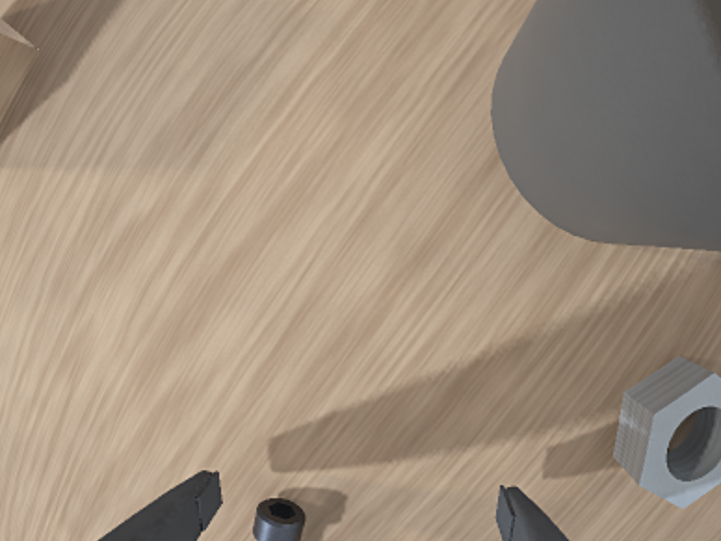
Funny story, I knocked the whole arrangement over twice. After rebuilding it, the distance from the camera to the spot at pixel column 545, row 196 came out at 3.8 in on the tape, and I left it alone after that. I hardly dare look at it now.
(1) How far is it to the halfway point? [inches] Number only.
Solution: 1.9
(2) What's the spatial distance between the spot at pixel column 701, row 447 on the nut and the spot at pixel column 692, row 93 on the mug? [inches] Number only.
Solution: 4.7
